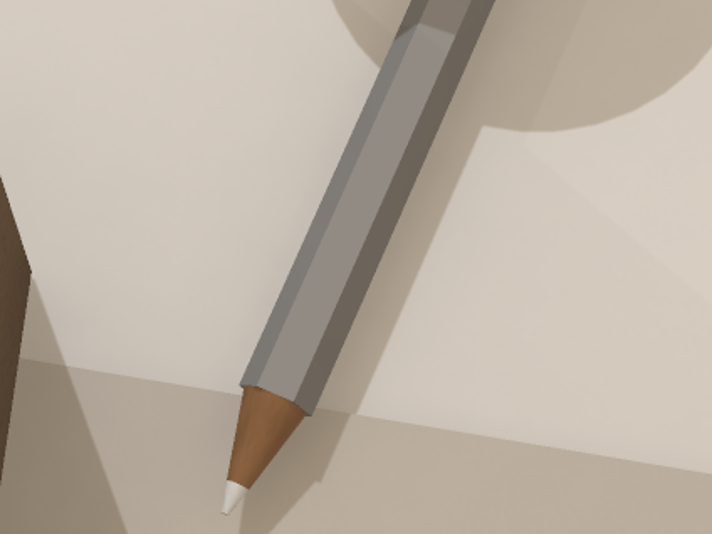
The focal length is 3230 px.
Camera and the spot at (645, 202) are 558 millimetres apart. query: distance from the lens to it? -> 558 millimetres
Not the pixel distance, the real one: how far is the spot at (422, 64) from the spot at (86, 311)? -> 71 millimetres
